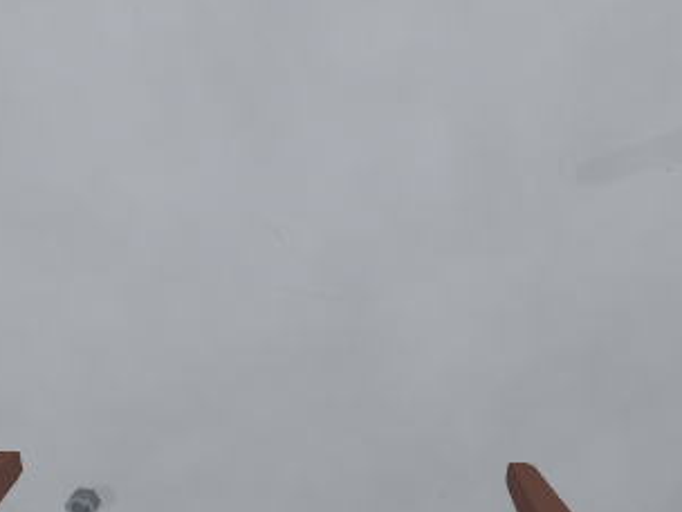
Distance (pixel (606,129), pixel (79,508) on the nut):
0.214 m.
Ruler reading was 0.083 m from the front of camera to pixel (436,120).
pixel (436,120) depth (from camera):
0.083 m.
